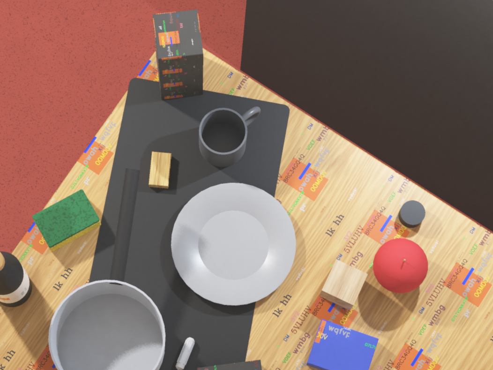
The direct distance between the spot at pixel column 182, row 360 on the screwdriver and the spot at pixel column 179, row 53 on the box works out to 0.46 meters.
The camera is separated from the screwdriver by 2.29 meters.
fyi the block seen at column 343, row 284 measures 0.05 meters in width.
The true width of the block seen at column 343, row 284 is 0.05 meters.
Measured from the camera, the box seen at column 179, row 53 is 2.07 meters away.
